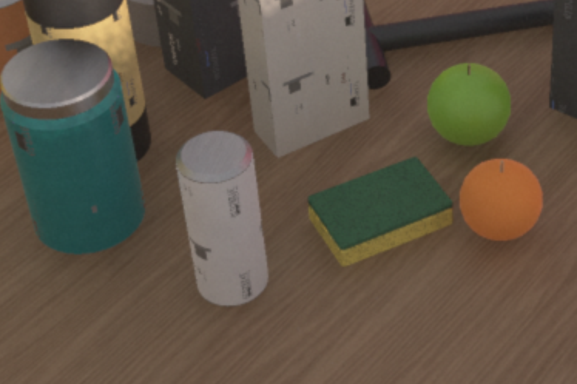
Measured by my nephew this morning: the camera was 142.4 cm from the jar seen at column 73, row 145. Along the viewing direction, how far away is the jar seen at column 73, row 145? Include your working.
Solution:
Distance from the camera ≈ 142.4 cm (given)
So the depth is 142.4 cm.
